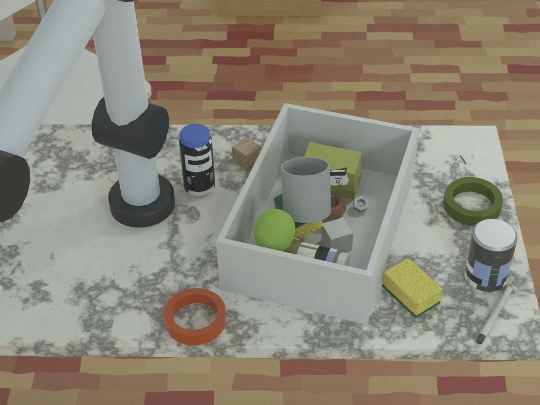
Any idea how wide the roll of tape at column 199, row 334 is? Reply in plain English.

I'd estimate 10 cm.

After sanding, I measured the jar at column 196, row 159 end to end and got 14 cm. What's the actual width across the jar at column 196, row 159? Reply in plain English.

6 cm

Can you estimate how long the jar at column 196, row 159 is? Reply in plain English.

14 cm.

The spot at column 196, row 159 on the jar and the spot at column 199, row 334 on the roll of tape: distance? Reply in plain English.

It comes to 34 cm.

